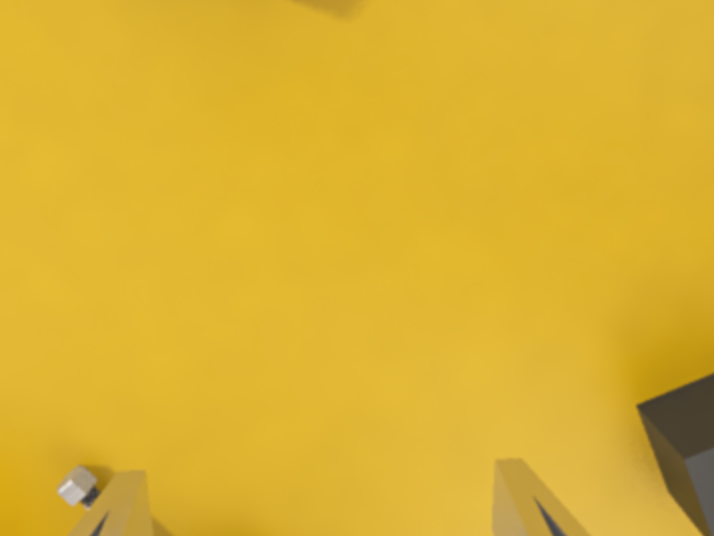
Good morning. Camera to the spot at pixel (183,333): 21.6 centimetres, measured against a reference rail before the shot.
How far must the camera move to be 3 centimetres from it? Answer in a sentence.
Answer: That would be 18.6 centimetres.
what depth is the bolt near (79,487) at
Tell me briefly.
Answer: 21.6 centimetres.
